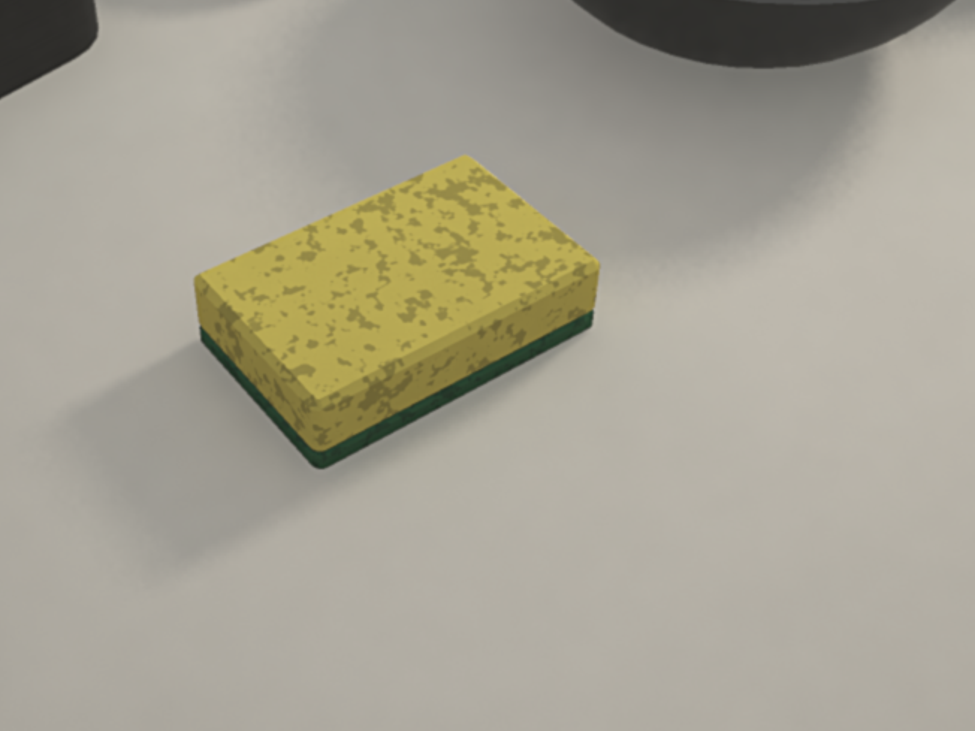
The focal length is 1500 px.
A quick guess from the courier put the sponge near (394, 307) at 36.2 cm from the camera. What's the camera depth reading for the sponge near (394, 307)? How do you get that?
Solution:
Actual span ≈ 9.4 cm
Endpoints: (239, 383), (547, 220)
Span in the image = √((547 - 239)² + (383 - 220)²) = 348 px
Depth = focal length × actual span / span in the image = 1500 × 9.4 / 348 = 40.5 cm
